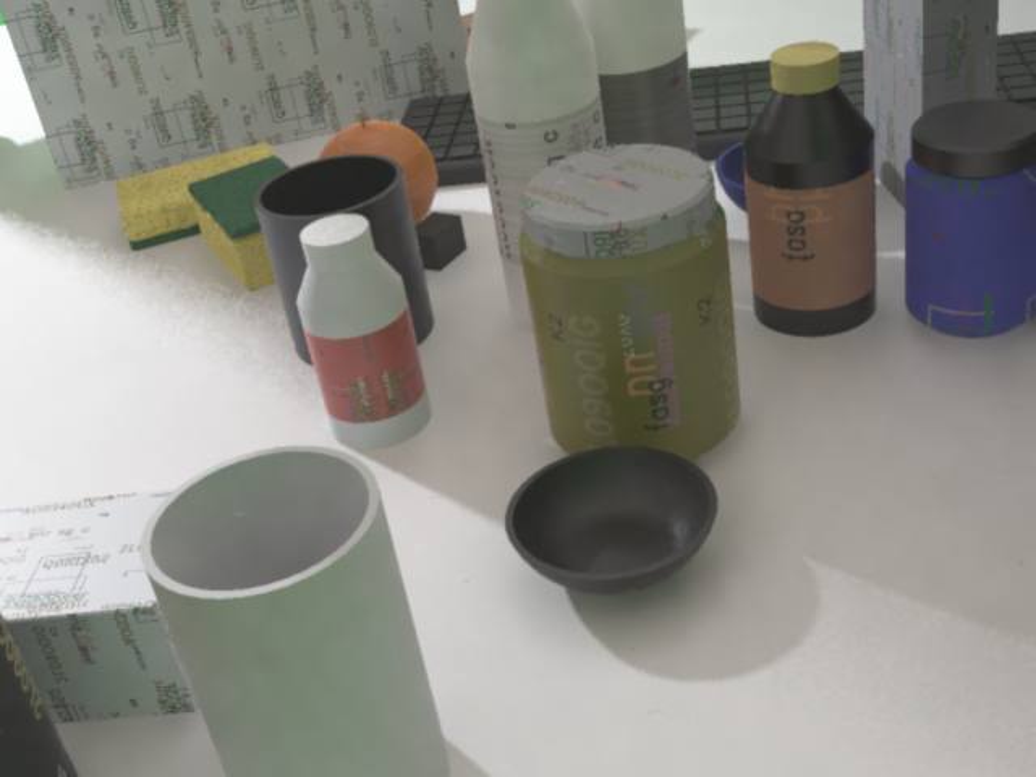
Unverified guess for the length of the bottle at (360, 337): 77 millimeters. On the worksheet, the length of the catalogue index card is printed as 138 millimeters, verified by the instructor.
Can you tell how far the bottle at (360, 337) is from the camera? 586 millimeters
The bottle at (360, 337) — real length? 106 millimeters
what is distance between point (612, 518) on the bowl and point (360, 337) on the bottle 137 millimeters
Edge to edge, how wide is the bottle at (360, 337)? 46 millimeters
